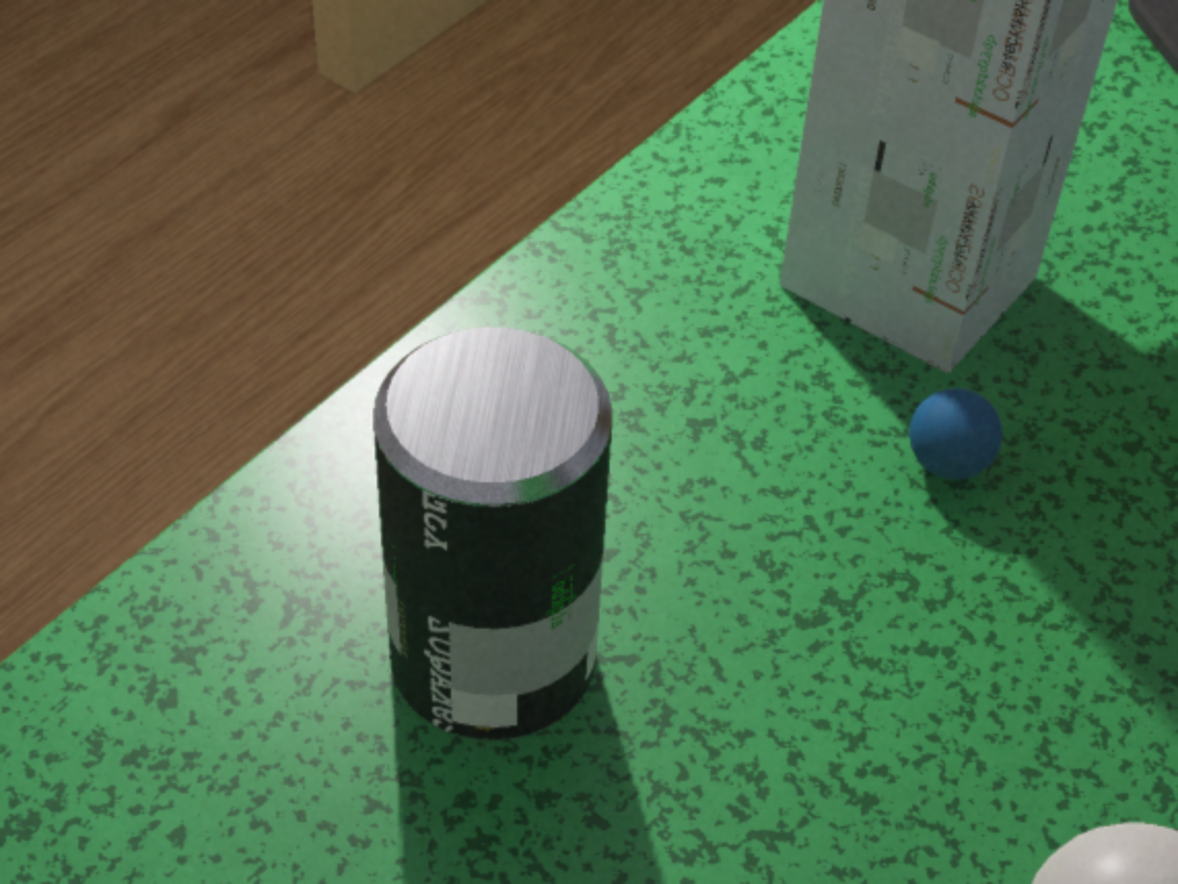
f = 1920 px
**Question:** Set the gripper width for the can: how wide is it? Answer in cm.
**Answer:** 6 cm

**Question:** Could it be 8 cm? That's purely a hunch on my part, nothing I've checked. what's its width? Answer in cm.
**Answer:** 6 cm

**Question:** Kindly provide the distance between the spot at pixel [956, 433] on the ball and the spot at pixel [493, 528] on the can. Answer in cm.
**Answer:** 21 cm

